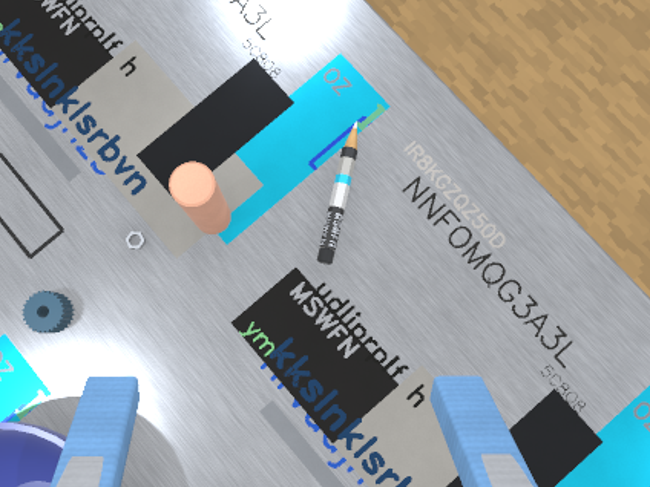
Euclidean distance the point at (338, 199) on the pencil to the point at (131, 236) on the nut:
0.12 meters
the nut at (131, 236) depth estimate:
0.346 meters
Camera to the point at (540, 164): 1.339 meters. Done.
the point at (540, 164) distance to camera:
1.339 meters
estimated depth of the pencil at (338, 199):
0.352 meters
